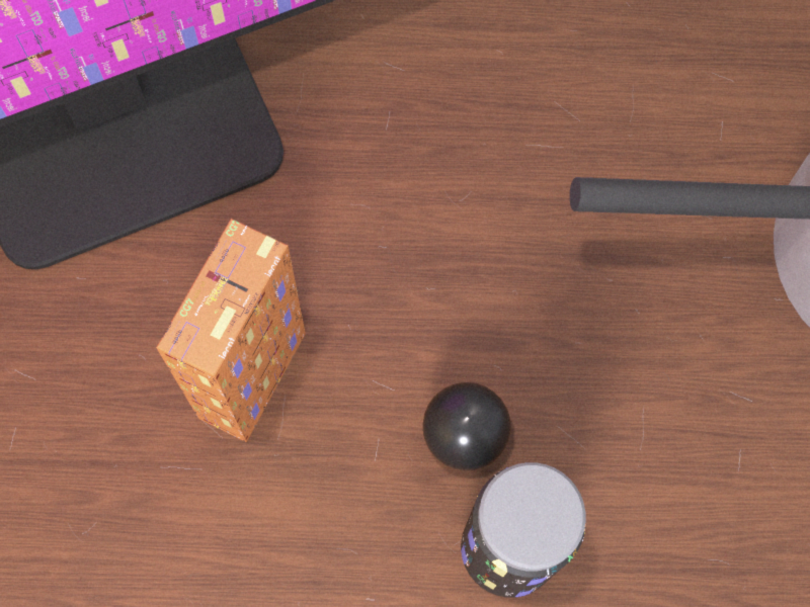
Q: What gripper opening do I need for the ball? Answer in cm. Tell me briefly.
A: Maybe 5.9 centimetres.
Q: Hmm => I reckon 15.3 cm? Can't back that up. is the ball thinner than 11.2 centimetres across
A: Yes
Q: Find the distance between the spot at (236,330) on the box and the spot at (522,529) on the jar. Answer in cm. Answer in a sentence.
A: That's roughly 20.1 centimetres.
